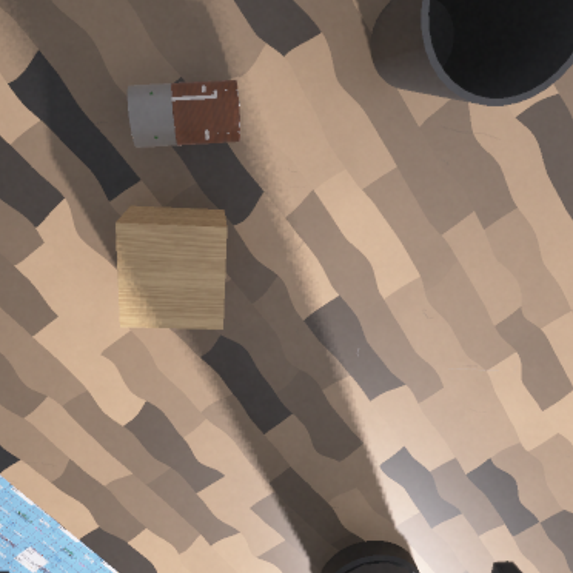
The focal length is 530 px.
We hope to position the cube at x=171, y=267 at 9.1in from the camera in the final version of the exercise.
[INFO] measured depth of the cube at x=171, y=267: 11.6in
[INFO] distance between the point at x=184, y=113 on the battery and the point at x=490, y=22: 6.6in
